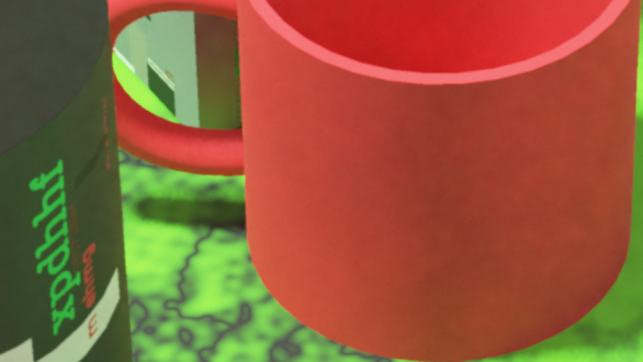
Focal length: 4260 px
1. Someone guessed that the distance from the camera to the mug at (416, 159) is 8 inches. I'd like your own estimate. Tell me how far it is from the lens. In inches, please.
Approx. 33.1 inches
